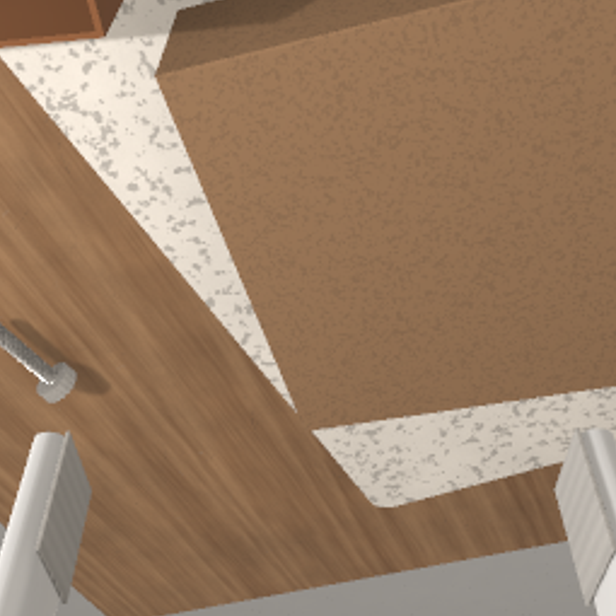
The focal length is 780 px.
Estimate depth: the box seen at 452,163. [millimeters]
251 mm.

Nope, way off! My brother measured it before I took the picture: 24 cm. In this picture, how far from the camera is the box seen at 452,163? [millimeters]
240 mm.

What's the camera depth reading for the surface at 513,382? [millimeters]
312 mm.

